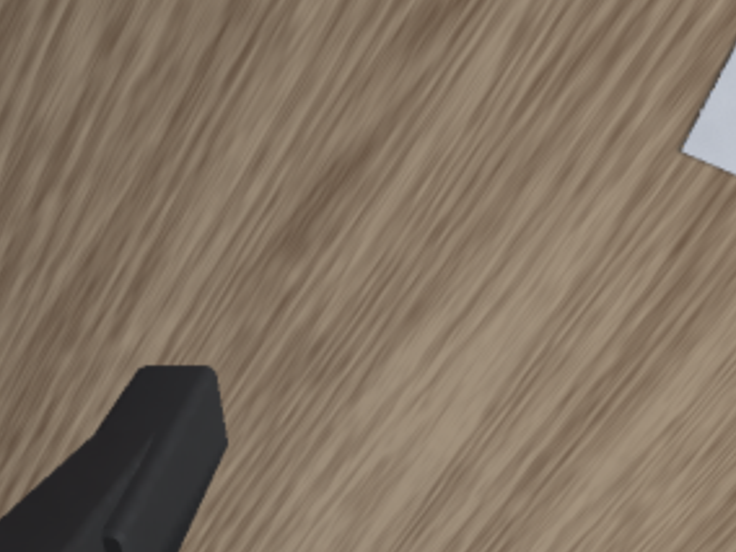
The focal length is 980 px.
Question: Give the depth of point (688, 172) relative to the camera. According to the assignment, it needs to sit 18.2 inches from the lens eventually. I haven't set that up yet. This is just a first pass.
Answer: Roughly 15.1 inches

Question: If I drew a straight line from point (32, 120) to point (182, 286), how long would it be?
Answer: Roughly 3.4 inches

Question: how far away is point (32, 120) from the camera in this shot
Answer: Roughly 15.9 inches

